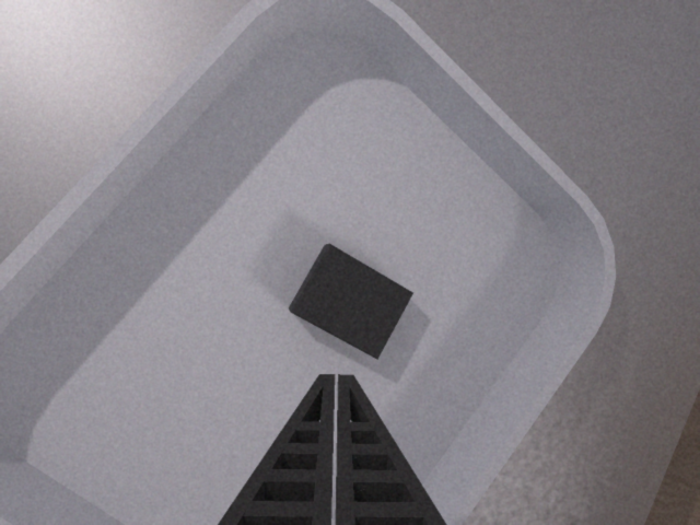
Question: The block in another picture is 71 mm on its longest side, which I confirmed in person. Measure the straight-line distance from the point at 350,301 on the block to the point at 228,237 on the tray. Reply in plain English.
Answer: It comes to 74 mm.

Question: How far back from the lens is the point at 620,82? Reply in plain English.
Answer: Close to 287 mm.

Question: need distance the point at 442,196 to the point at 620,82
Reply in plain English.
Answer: Around 150 mm.

